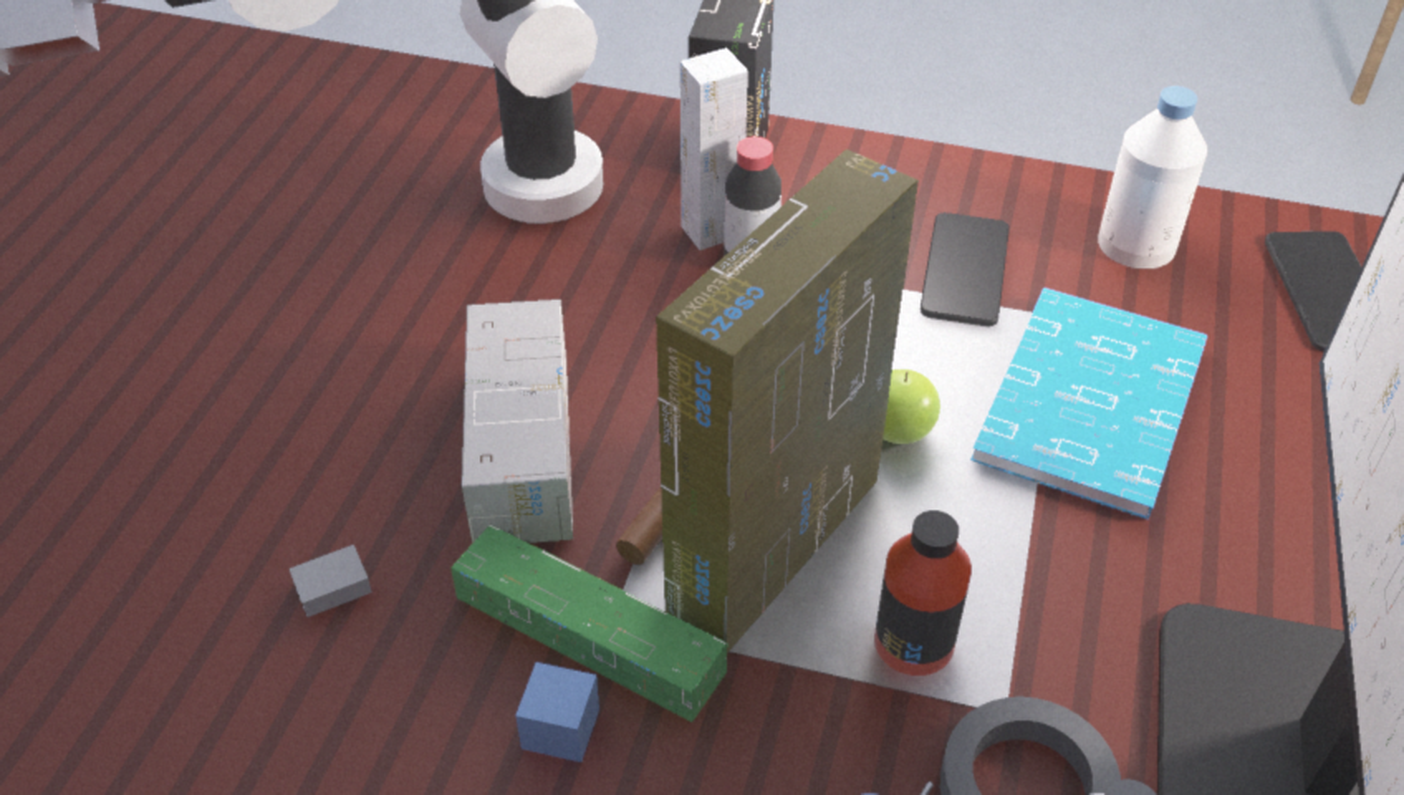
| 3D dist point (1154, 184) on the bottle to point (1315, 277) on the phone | 0.18 m |
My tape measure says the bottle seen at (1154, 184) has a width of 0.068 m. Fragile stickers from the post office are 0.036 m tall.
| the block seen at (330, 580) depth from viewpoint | 1.023 m |
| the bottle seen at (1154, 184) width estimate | 0.068 m |
